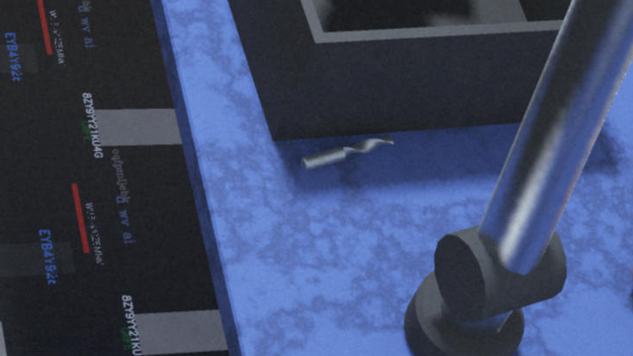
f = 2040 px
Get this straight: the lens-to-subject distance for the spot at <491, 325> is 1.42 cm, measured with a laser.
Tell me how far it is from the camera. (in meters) About 1.42 meters, going by the photo. Is 1.42 cm a typo?
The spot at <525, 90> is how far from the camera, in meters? about 1.57 meters
